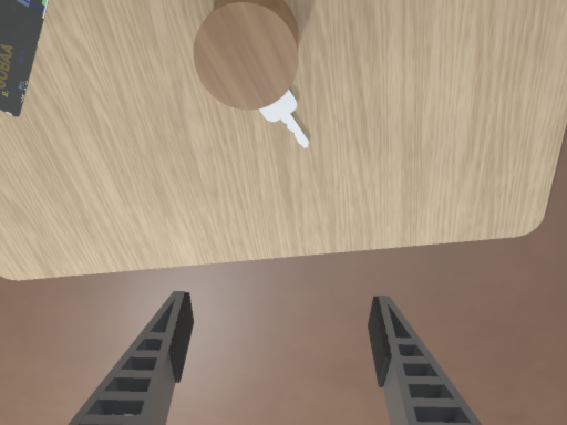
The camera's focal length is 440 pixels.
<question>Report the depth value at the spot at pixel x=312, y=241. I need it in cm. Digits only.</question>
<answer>34</answer>
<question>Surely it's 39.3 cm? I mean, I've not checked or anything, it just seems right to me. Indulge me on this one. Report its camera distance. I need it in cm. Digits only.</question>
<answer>34</answer>
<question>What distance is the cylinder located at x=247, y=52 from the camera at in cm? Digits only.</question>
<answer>21.4</answer>
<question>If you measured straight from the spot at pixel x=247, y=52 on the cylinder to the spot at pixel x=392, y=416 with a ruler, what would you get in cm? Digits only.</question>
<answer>17.1</answer>
